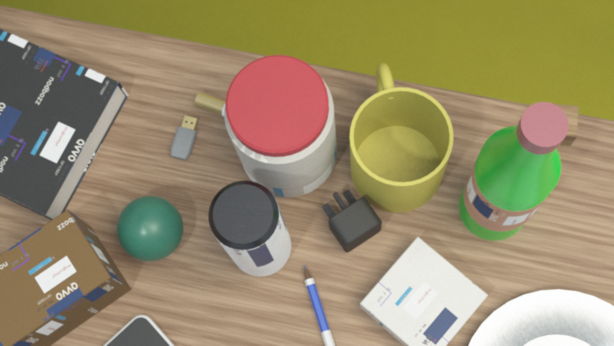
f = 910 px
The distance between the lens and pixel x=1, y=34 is 833 mm.
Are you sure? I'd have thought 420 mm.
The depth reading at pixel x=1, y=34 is 833 mm.
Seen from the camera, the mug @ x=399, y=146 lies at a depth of 817 mm.
